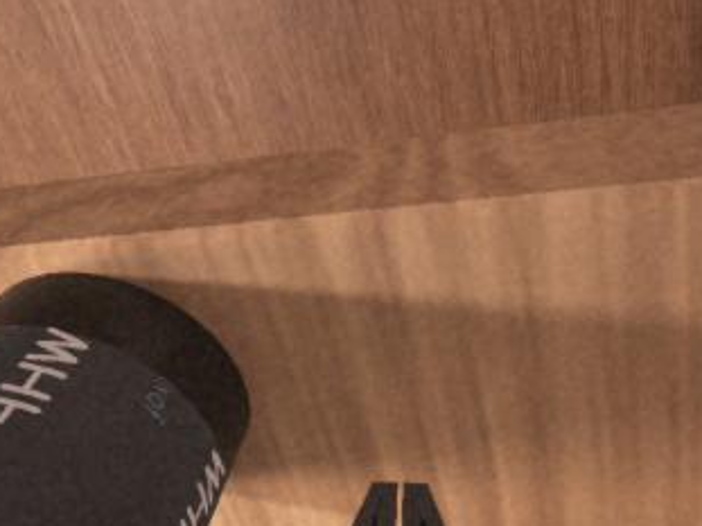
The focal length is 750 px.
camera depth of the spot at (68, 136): 88.7 cm.
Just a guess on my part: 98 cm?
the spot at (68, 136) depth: 88.7 cm.
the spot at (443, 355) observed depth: 13.3 cm.
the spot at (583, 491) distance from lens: 14.6 cm.
